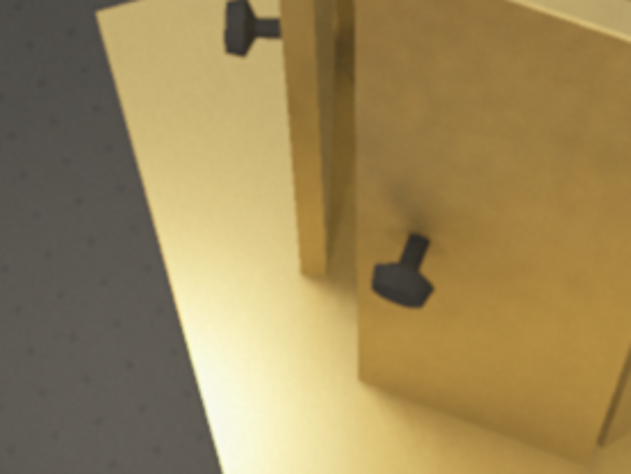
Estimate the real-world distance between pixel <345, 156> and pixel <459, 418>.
0.16 meters
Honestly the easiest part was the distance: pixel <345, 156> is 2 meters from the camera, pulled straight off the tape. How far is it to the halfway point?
1 meter
